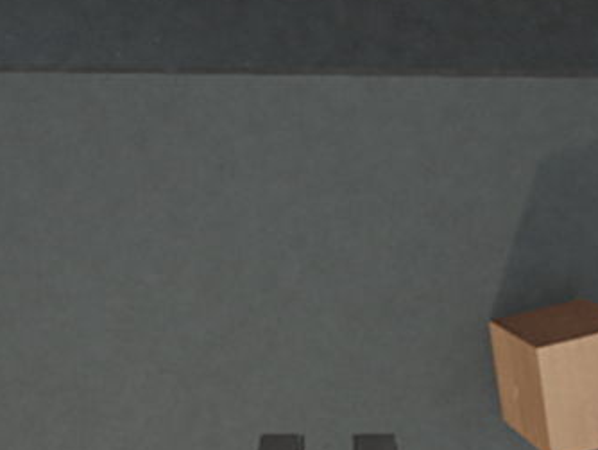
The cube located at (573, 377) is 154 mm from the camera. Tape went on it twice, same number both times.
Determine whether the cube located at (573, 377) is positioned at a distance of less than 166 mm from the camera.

Yes

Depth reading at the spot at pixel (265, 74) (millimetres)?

160 mm

